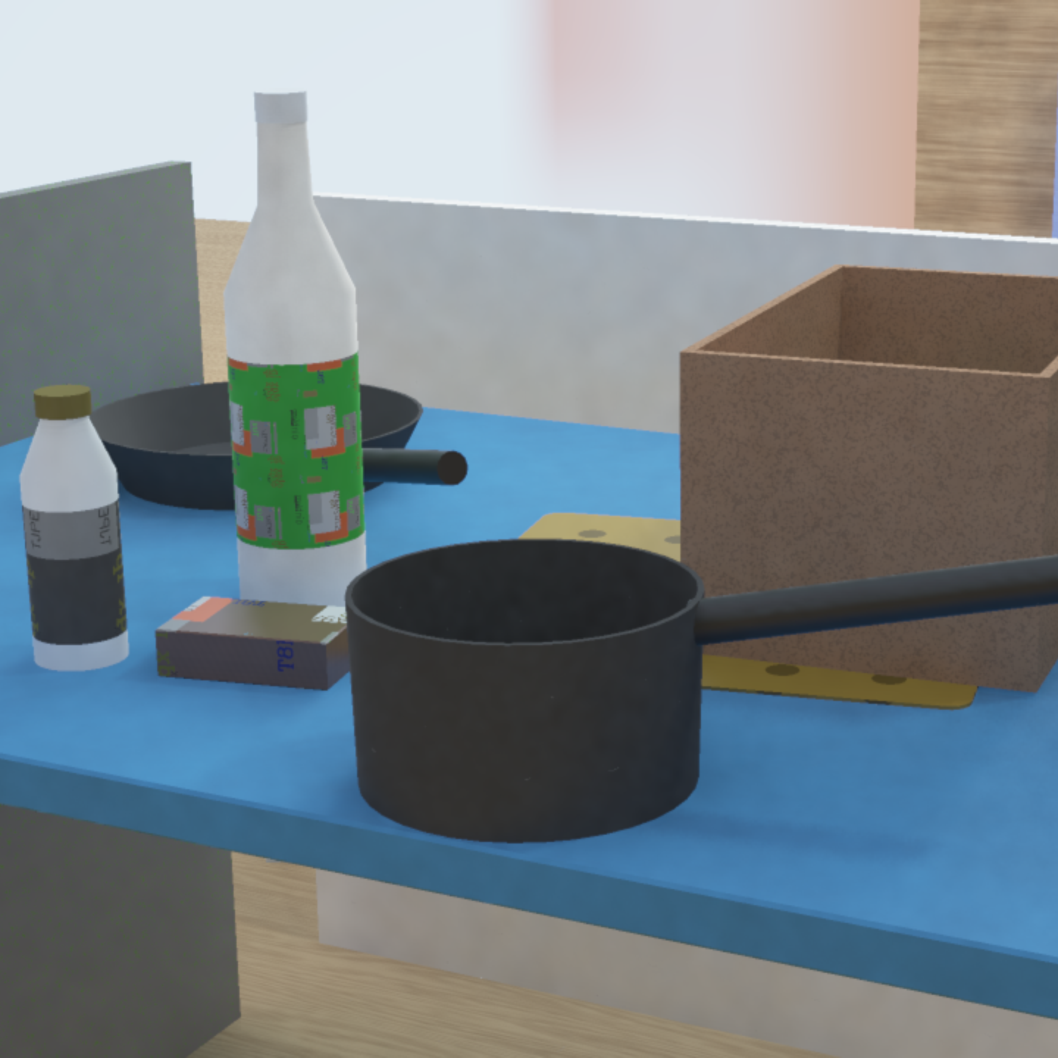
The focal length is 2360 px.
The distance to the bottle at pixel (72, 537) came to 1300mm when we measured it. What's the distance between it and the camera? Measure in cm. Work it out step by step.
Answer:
Depth ≈ 130.0 cm, as given
Answer: 130.0 cm
